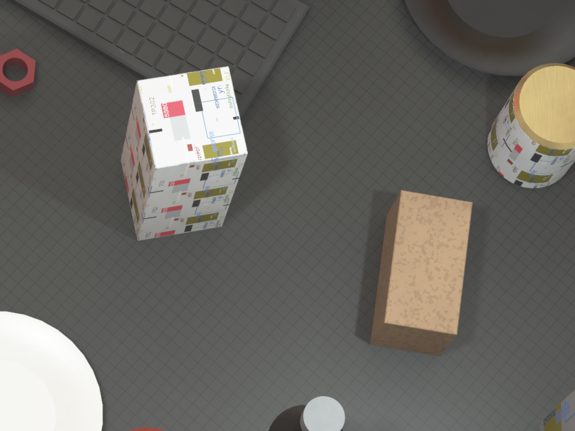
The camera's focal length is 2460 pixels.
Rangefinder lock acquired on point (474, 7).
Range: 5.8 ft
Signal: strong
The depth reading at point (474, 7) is 5.8 ft.
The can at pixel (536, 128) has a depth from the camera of 5.4 ft.
